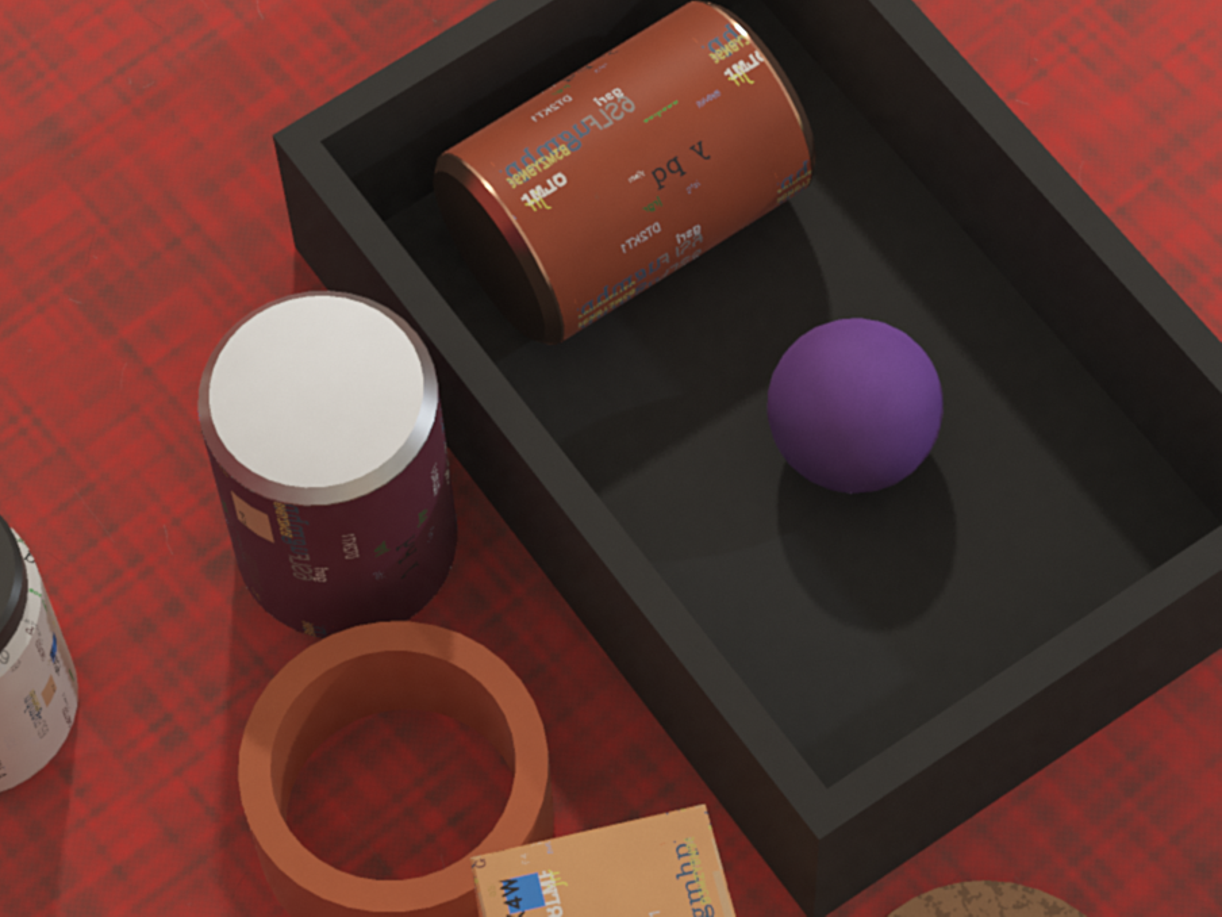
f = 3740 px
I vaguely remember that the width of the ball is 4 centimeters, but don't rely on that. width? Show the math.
Distance from the camera ~ 120.2 cm
Edges: (768, 405), (942, 405)
Size in pixels = 942 - 768 = 174 px
True size = distance from the camera * size in pixels / focal length = 120.2 * 174 / 3740 = 5.6 cm
